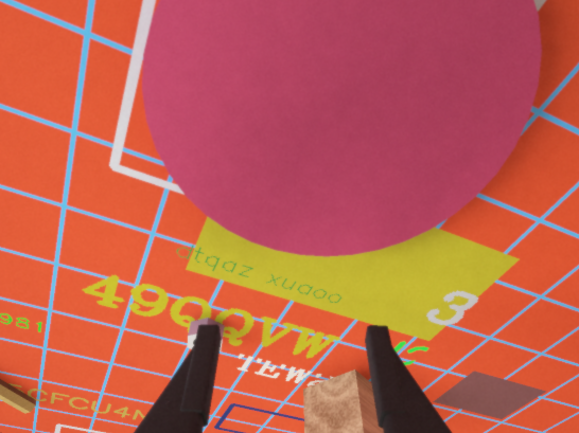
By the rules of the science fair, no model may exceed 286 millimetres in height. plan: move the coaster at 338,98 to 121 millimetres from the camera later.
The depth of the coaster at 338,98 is 103 millimetres.
